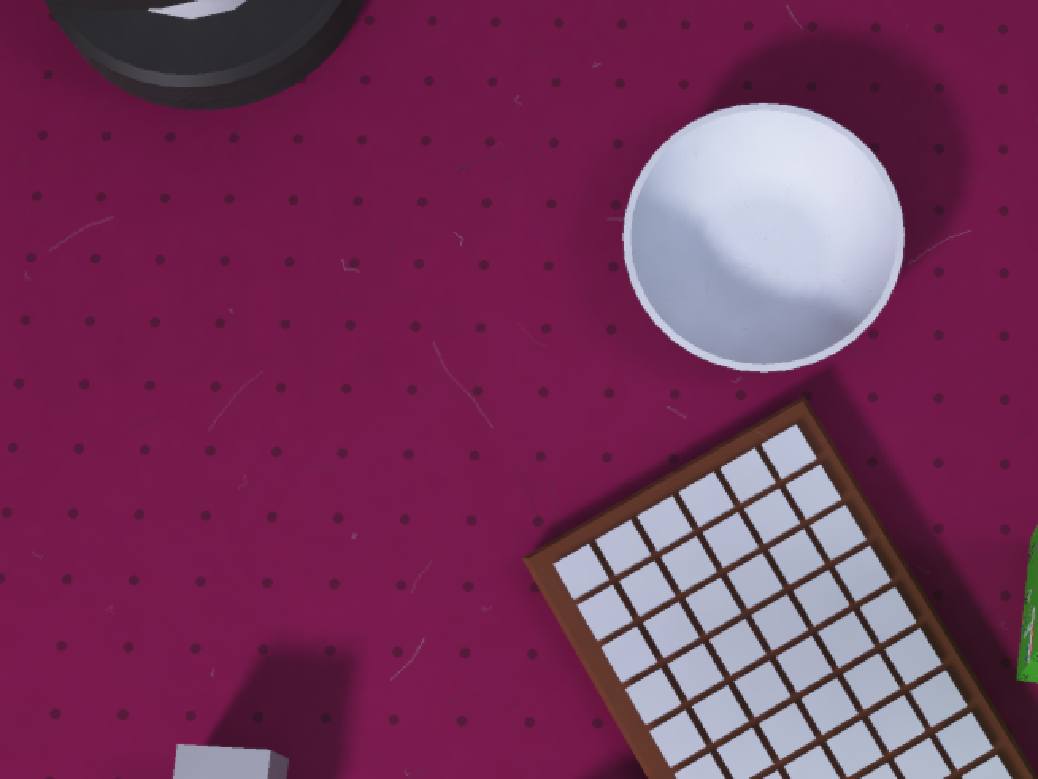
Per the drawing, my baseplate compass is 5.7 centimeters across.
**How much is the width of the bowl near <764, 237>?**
11.2 centimeters

